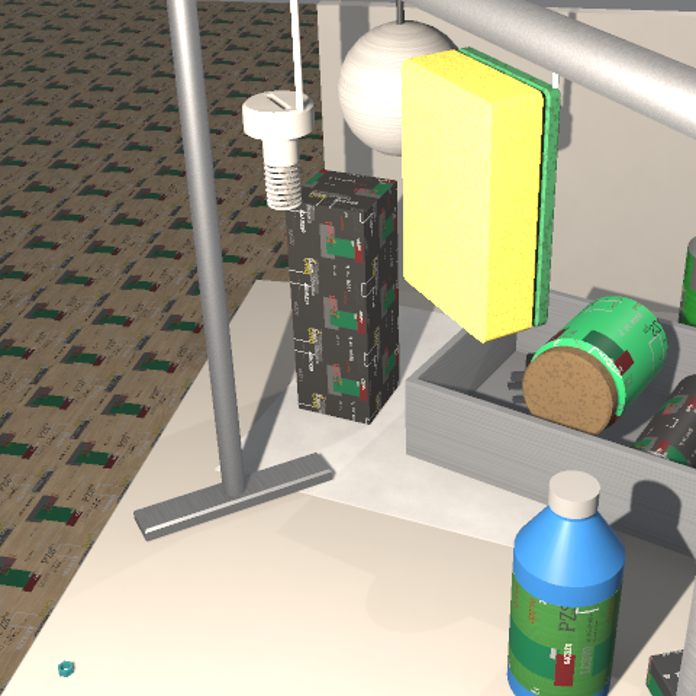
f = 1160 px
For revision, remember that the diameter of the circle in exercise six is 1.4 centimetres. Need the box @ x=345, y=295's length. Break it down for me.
Depth ≈ 100.5 cm
Endpoints: (340, 172), (345, 417)
Size in pixels = √((345 − 340)² + (417 − 172)²) = 245 px
Real size = depth × size in pixels / focal length = 100.5 × 245 / 1160 = 21.2 cm
